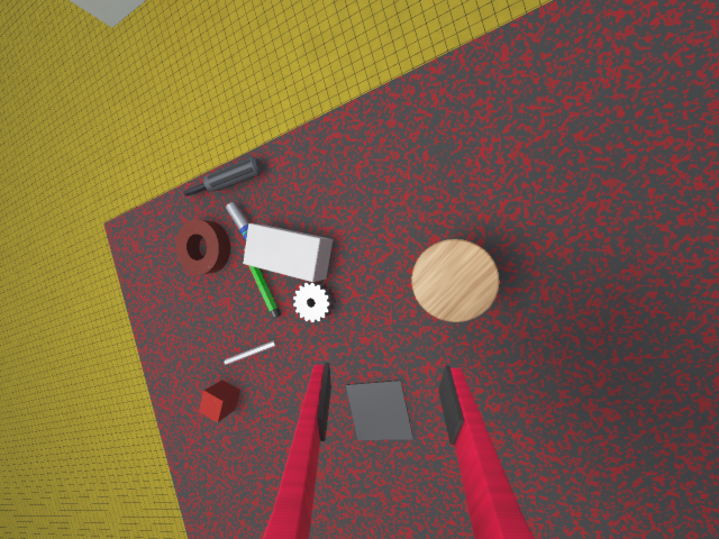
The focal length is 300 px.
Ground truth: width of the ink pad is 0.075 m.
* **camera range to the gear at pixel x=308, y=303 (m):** 0.32
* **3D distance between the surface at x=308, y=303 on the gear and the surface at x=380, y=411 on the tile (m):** 0.138
